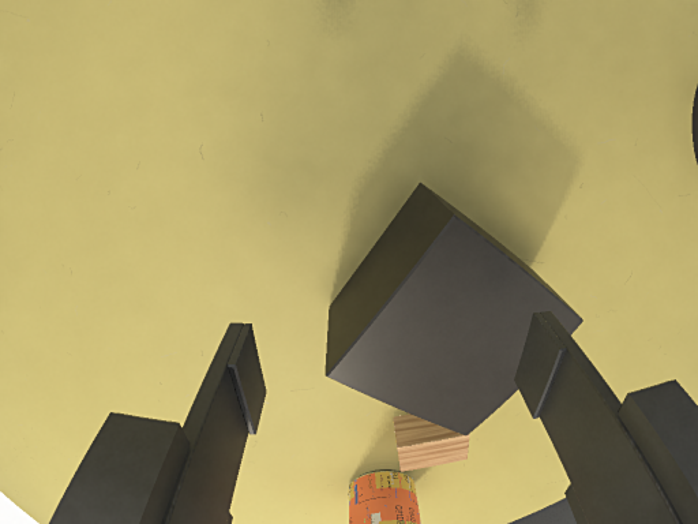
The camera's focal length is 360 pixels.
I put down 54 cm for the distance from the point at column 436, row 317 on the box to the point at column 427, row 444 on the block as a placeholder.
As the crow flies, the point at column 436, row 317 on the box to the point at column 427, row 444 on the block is 11.5 cm.
